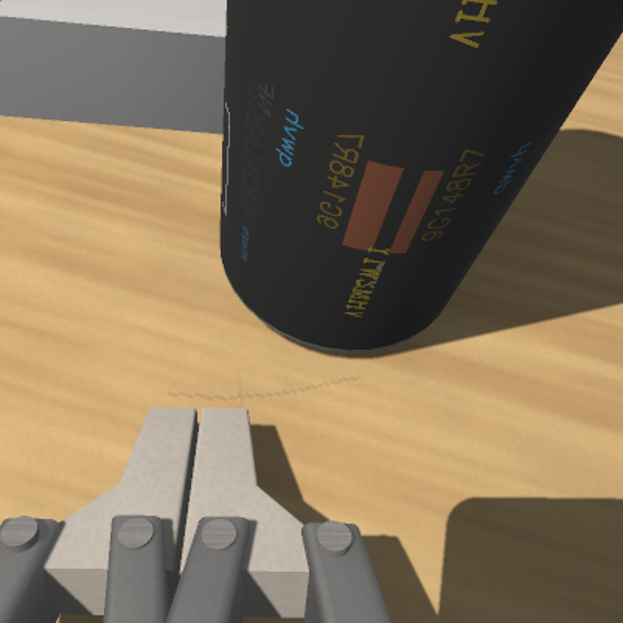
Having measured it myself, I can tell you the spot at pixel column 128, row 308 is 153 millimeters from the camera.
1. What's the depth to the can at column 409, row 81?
About 84 millimeters.
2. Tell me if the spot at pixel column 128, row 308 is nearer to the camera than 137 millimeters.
No.
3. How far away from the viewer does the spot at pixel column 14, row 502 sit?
About 122 millimeters.
